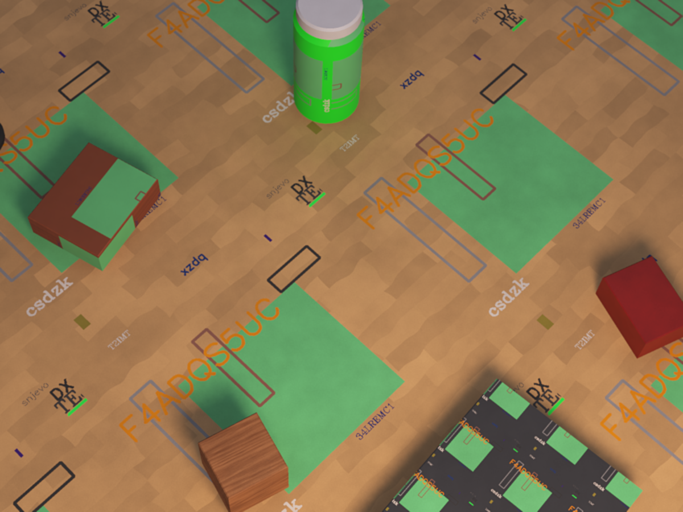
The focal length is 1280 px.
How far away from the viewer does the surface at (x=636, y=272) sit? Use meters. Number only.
1.119
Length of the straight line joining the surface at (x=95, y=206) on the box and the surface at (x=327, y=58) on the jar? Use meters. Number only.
0.244
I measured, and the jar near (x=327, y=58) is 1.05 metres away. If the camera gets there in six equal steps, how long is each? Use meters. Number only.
0.175
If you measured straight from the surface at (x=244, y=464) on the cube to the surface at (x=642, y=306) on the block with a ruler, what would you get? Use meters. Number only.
0.346
